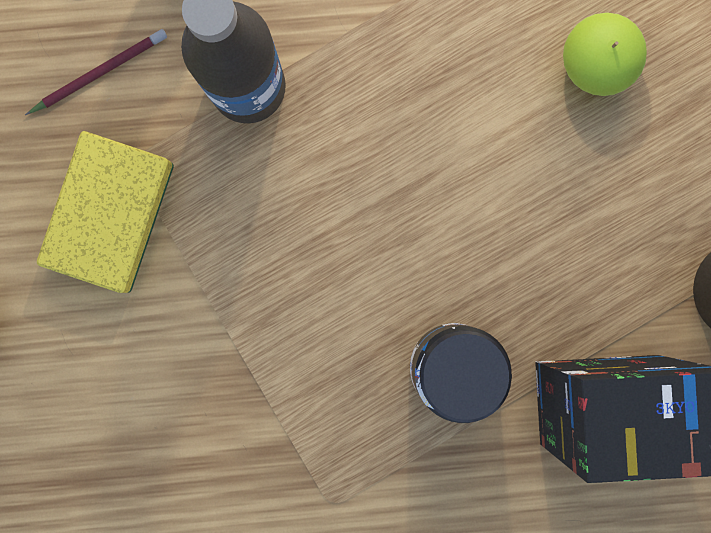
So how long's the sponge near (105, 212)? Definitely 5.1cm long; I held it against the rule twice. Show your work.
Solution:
Physical span = 5.1 cm (your figure)
So the length is 5.1 cm.
